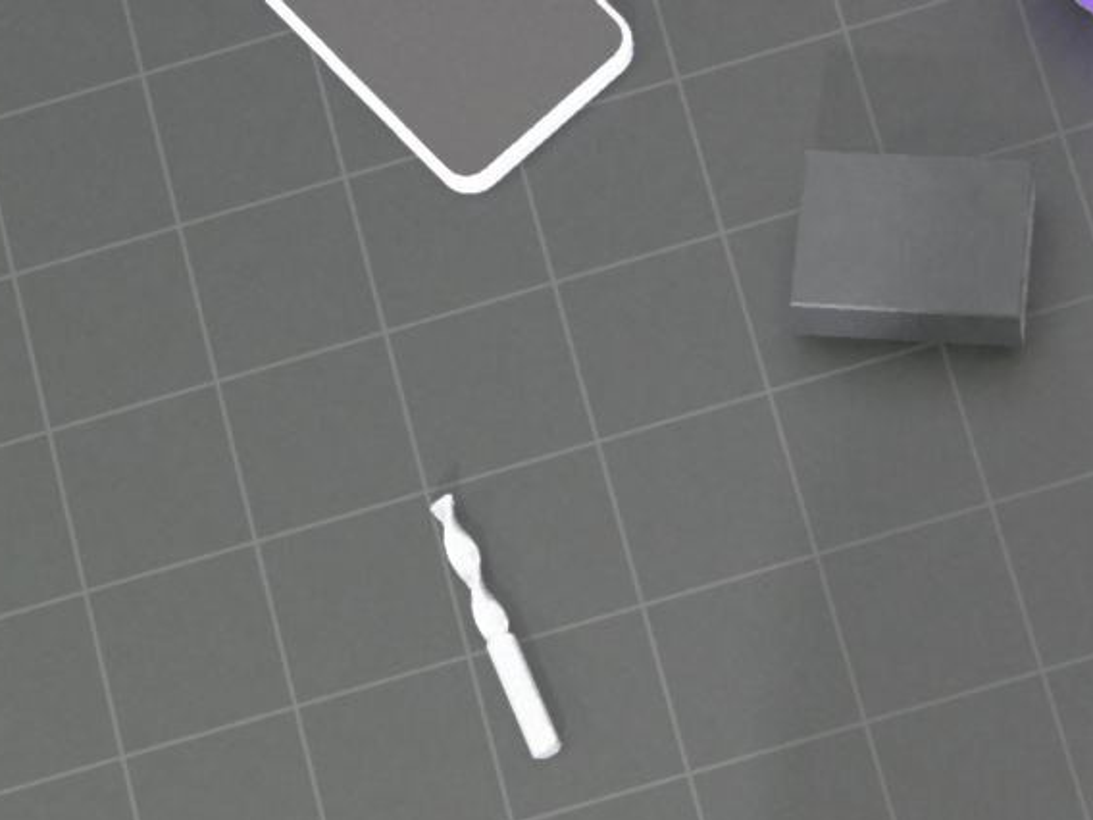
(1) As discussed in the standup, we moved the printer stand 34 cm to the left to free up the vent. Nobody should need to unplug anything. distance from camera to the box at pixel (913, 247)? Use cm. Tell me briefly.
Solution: Around 93 cm.
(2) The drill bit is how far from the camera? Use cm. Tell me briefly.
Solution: It's roughly 93 cm from the lens.
